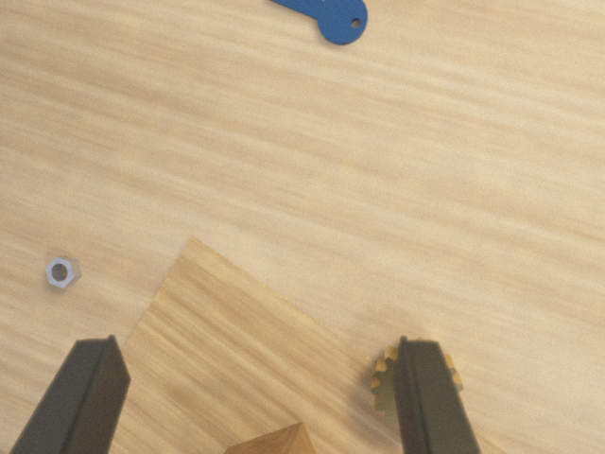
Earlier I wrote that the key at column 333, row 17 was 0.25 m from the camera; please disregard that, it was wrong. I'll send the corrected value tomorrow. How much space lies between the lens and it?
0.204 m
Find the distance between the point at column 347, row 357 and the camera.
0.21 m
